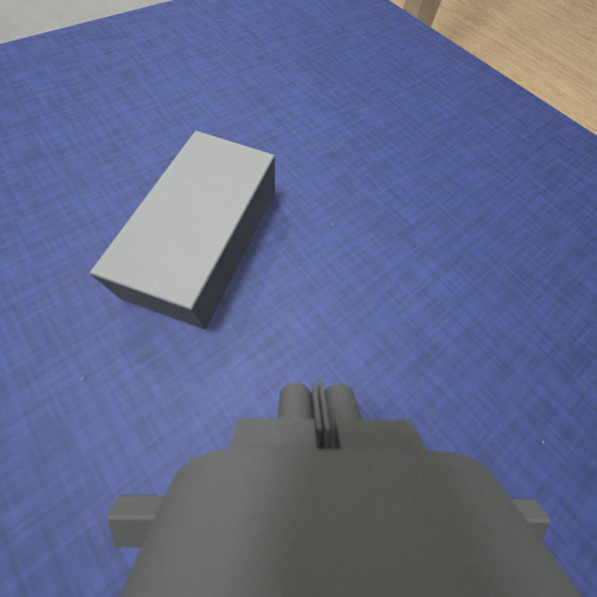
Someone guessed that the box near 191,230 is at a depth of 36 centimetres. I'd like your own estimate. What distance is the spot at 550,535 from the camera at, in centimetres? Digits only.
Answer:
15.9
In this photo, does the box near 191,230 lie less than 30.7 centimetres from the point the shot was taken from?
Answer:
yep
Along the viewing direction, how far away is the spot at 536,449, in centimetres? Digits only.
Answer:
17.6
